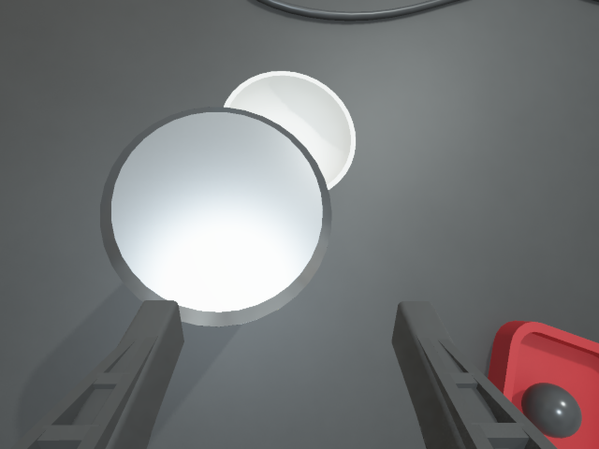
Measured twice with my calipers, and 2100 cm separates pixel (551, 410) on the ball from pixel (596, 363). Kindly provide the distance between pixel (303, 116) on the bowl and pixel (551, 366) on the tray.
23.7 cm
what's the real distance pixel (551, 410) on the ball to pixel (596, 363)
Roughly 7.5 cm. The 2100 cm figure must have the wrong number or unit.
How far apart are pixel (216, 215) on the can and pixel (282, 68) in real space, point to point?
18.7 cm
